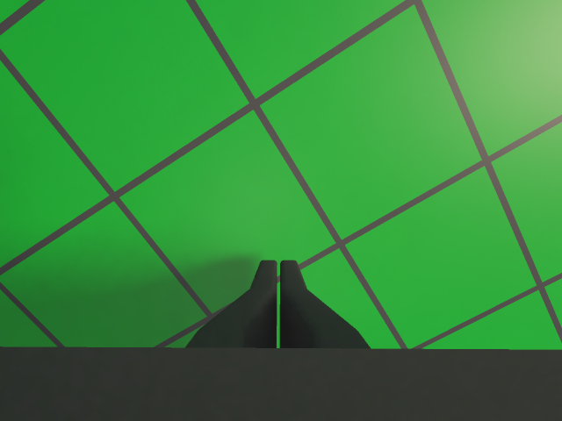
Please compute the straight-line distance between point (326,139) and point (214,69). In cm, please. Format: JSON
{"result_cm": 4}
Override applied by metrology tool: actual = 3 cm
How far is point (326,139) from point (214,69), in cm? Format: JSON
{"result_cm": 3}
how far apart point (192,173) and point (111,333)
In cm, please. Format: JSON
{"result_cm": 5.3}
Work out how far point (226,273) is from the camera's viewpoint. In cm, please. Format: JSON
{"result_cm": 9}
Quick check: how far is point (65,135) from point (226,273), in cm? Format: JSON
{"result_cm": 5.1}
